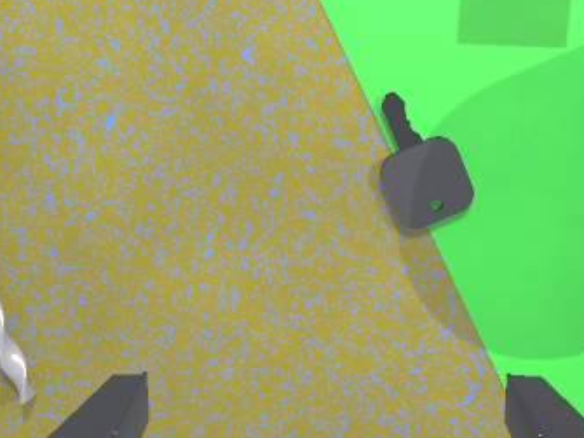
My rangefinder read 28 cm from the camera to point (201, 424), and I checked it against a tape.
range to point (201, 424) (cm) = 28
